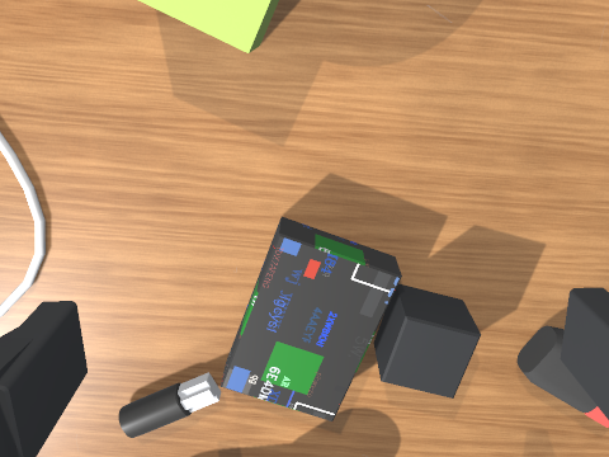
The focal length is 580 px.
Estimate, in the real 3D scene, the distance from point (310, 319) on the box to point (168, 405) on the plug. approx. 8 centimetres
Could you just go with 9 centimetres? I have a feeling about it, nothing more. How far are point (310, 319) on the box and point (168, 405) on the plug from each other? approx. 8 centimetres
